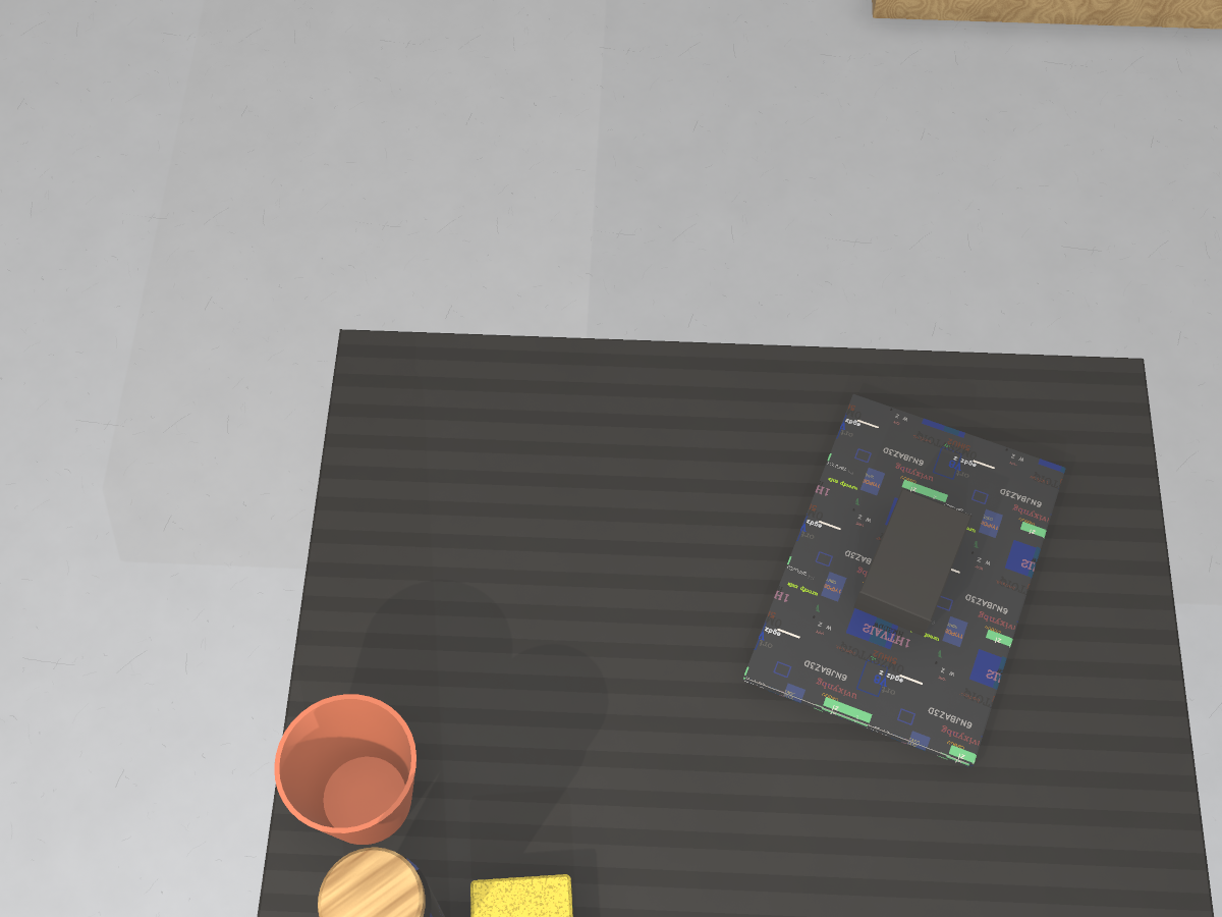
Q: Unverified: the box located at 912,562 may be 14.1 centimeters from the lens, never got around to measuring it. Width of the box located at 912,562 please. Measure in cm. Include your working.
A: Distance from the camera ≈ 103.3 cm
Endpoints: (878, 548), (948, 576)
Size in pixels = √((948 - 878)² + (576 - 548)²) = 75 px
Focal length ≈ 1570 px
Real size = distance from the camera × size in pixels / focal length = 103.3 × 75 / 1570 = 4.9 cm
